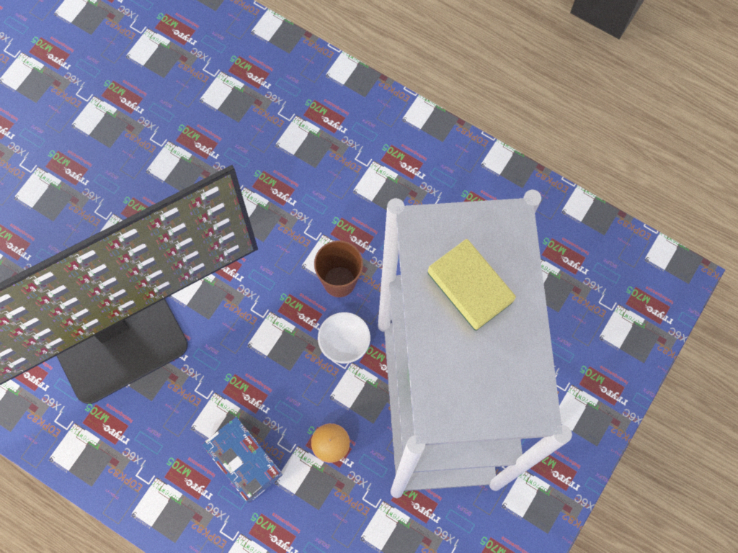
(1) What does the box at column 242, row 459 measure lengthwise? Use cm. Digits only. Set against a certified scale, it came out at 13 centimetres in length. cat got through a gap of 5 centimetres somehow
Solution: 13
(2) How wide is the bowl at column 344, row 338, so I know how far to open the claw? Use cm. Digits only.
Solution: 9
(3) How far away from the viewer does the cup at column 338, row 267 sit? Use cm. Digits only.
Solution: 194
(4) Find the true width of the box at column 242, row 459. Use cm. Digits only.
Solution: 8
